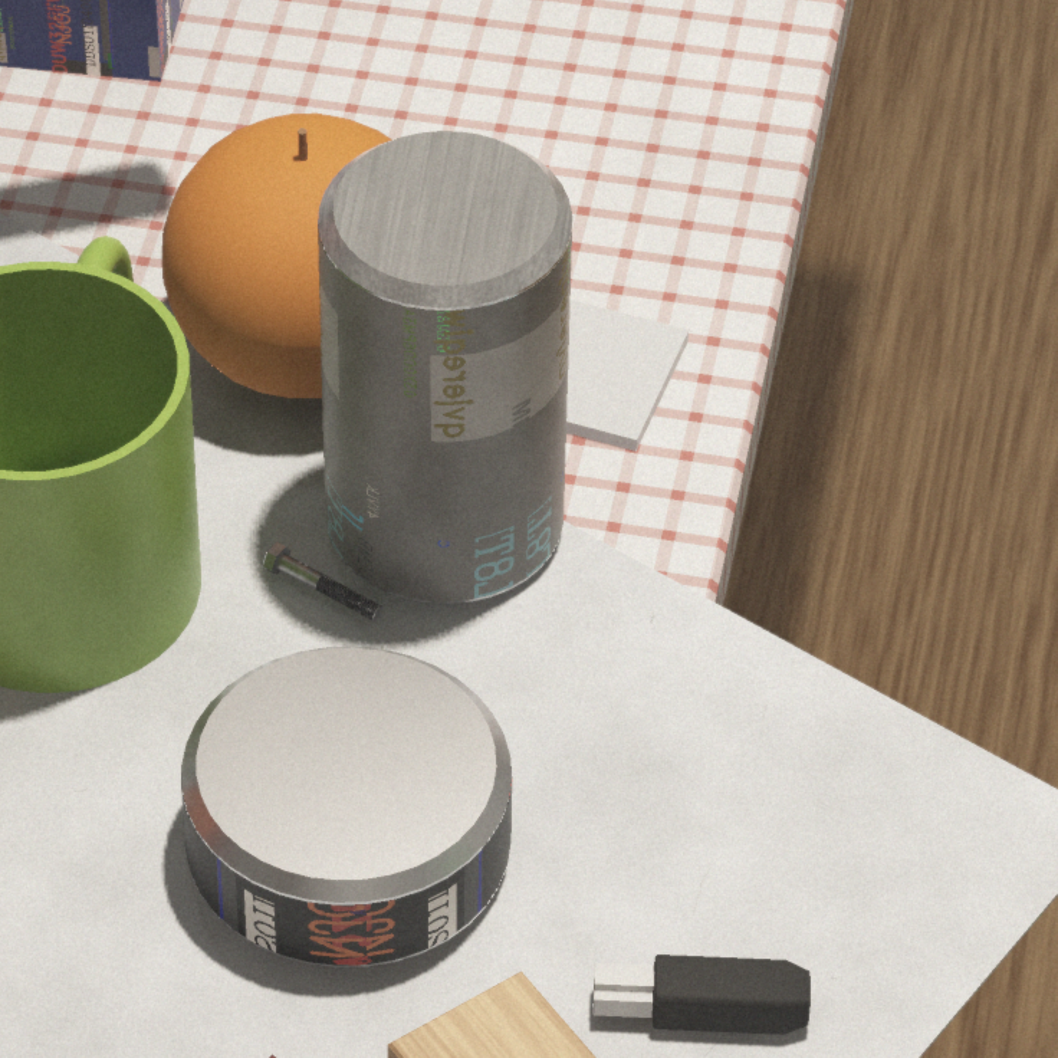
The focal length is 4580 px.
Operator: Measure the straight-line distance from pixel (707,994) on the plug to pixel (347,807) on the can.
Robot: 0.1 m
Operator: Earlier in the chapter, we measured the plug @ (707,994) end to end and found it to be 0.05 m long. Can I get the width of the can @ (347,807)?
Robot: 0.08 m
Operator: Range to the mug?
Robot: 1.11 m
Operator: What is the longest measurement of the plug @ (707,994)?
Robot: 0.05 m
